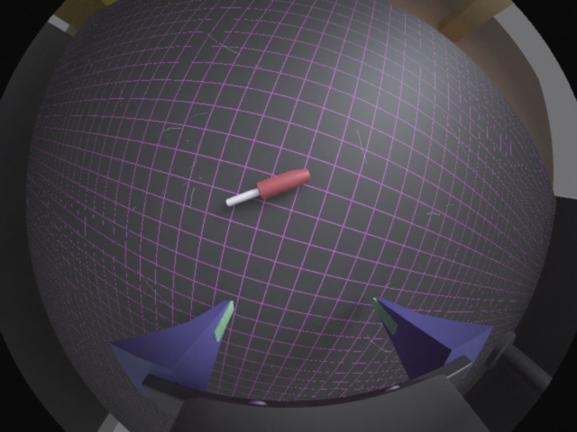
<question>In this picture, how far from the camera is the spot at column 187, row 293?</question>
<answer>10.5 cm.</answer>
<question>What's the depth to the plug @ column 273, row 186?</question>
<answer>8.8 cm.</answer>
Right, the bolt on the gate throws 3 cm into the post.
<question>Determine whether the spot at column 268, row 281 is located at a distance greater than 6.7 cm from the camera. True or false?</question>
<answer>True.</answer>
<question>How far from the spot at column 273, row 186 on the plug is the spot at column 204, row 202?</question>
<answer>4 cm.</answer>
